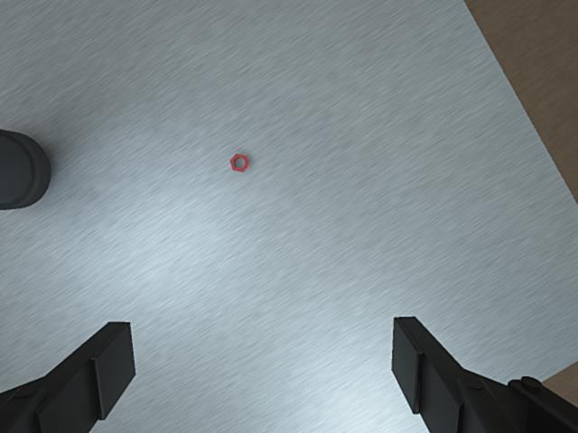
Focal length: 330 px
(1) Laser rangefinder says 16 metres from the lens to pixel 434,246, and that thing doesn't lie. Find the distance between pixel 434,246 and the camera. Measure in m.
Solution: I think there's been a mix-up: it looks like 0.402 metres, not 16 metres.
